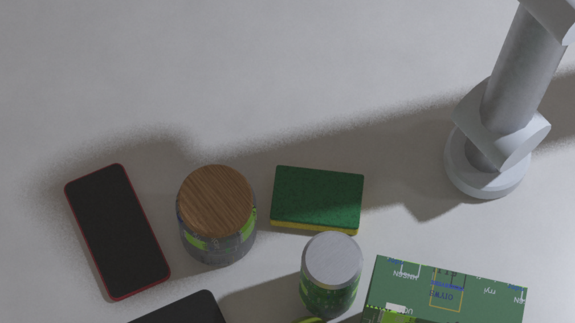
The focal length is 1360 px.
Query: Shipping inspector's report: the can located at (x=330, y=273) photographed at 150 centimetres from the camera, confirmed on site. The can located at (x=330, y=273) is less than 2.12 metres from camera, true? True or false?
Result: True.
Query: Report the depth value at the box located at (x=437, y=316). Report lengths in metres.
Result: 1.39
